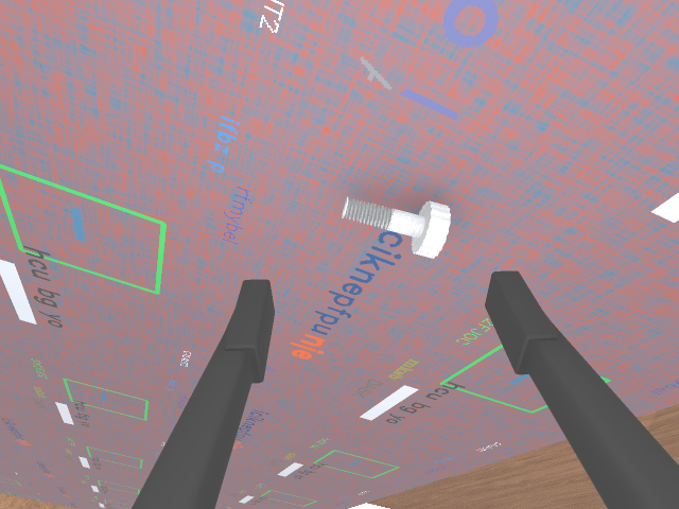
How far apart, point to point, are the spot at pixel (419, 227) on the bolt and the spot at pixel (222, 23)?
Around 8.5 centimeters.
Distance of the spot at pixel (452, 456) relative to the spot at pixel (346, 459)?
That's roughly 10.7 centimeters.
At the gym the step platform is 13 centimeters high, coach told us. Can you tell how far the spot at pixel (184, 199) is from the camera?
Depth: 16.4 centimeters.
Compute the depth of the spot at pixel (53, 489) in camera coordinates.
85.1 centimeters, roughly.
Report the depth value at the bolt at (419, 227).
About 14.1 centimeters from the camera.
